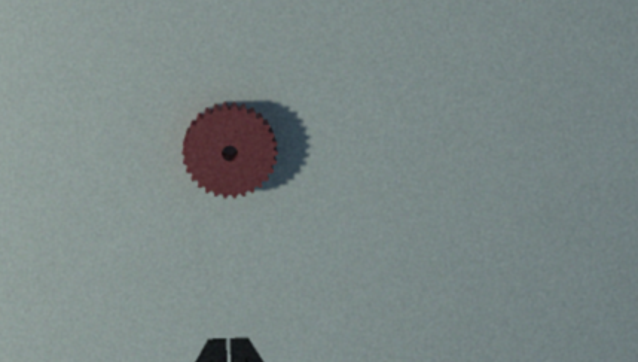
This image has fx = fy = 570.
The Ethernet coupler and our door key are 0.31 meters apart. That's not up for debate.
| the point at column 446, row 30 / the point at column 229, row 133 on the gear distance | 0.123 meters. |
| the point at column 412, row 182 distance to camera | 0.308 meters. |
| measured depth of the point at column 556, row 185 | 0.324 meters. |
